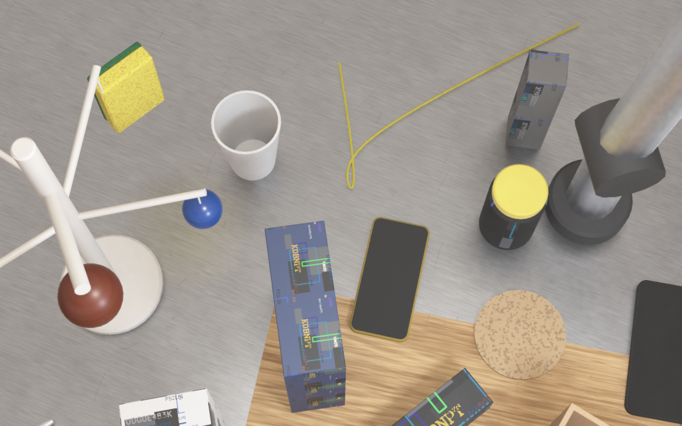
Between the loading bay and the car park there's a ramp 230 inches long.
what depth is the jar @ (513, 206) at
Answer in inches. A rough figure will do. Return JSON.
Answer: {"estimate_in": 50}
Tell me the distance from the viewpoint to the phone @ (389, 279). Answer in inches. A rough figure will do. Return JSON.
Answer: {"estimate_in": 53}
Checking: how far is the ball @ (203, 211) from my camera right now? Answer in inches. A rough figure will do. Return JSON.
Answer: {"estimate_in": 44}
